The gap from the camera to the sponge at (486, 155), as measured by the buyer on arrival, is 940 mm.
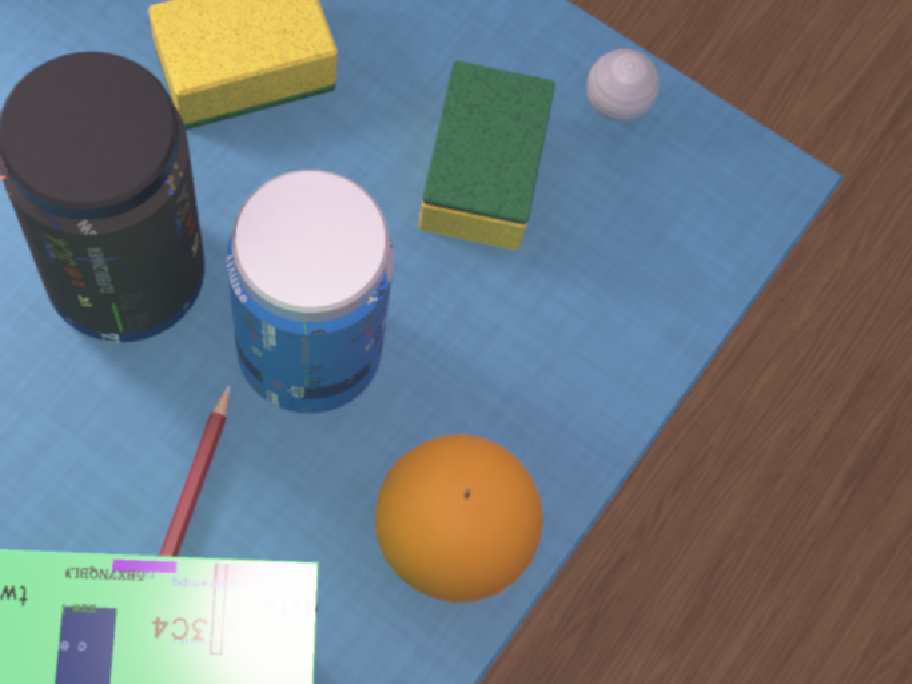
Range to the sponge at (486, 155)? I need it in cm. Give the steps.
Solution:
Depth = 94.0 cm (given)
So the depth is 94.0 cm.
